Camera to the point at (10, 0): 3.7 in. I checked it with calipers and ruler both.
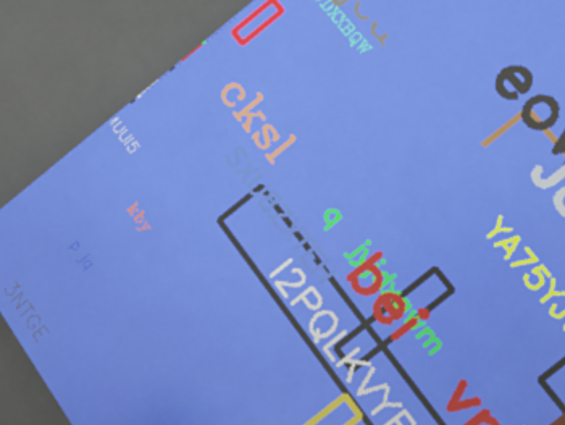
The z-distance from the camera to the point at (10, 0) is 3.7 in.
